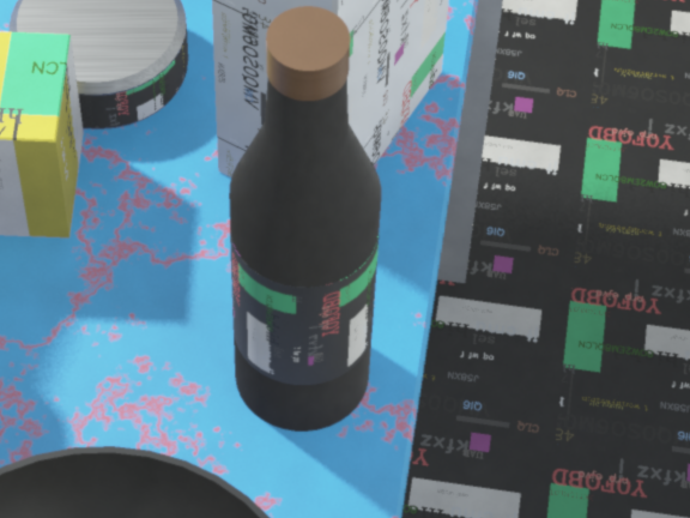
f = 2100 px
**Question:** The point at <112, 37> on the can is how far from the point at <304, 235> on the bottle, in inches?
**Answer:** 9.4 in.

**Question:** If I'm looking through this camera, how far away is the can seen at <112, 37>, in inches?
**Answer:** 39.4 in.

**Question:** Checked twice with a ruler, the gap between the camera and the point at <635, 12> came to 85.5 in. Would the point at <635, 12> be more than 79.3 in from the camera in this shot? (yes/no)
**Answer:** Yes.

